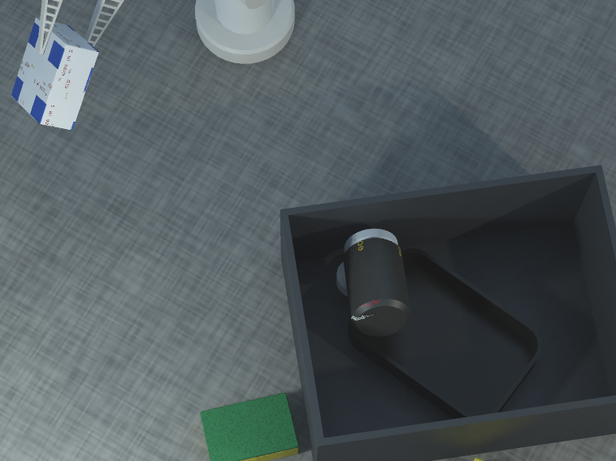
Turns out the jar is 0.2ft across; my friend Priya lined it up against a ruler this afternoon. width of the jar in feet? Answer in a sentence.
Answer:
For the jar, the width is 0.2ft.
